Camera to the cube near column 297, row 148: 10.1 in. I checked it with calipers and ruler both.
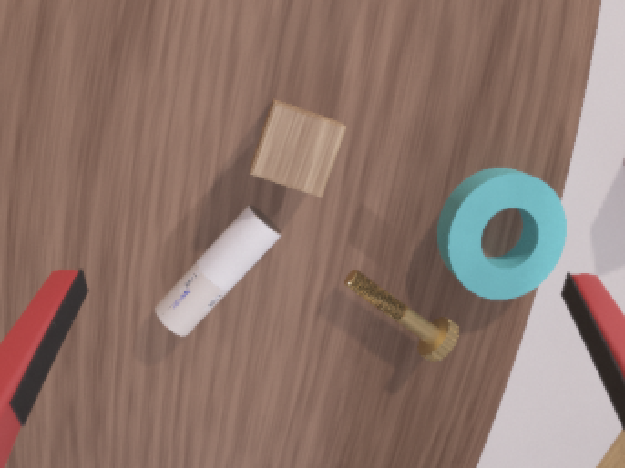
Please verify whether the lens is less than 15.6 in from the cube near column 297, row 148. yes
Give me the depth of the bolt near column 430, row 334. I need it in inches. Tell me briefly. The camera is 12.1 in from the bolt near column 430, row 334.
